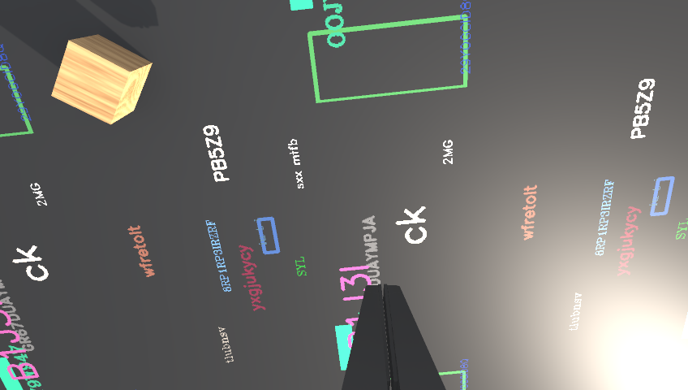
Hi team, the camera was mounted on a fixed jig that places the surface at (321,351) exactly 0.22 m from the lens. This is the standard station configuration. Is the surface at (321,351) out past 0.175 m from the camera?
Yes
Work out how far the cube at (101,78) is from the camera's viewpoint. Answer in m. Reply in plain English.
Relative to the camera, the cube at (101,78) sits at a depth of 0.148 m.
